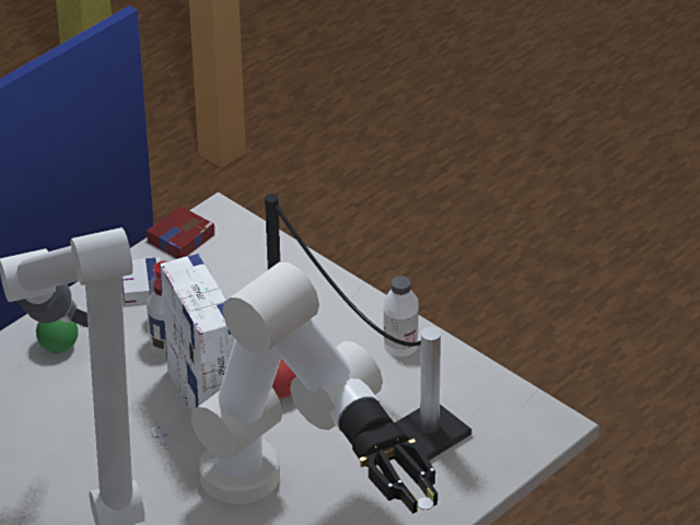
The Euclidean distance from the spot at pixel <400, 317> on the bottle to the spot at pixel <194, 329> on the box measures 0.37 m.
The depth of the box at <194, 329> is 3.79 m.
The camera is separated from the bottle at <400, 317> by 4 m.
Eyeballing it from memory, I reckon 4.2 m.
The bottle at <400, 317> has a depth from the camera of 4 m.
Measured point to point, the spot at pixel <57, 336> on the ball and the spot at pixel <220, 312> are 0.35 m apart.
